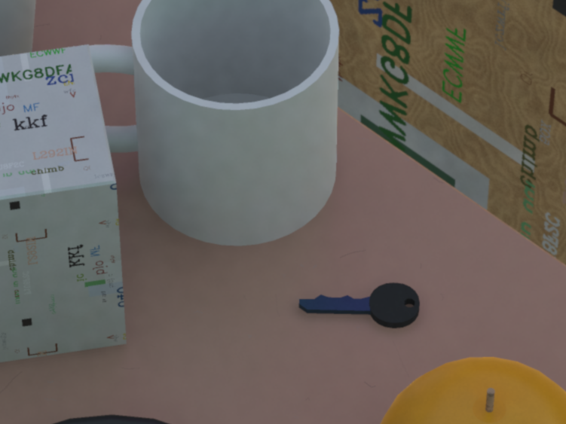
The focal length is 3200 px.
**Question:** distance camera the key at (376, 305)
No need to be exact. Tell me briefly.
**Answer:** Looks like 1.15 m.

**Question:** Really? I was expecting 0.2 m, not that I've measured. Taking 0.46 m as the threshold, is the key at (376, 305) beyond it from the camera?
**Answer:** Yes

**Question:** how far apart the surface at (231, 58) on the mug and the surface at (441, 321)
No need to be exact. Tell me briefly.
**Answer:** Approximately 0.13 m.

